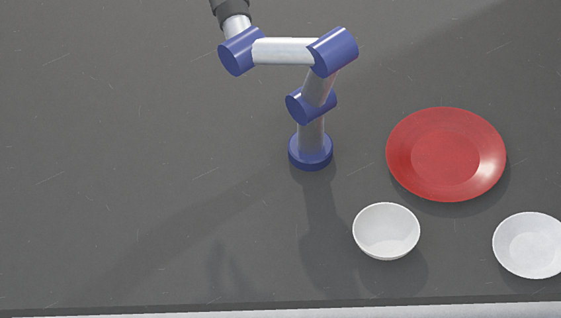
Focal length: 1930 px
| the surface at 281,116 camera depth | 4.12 m |
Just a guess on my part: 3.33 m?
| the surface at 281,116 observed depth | 4.12 m |
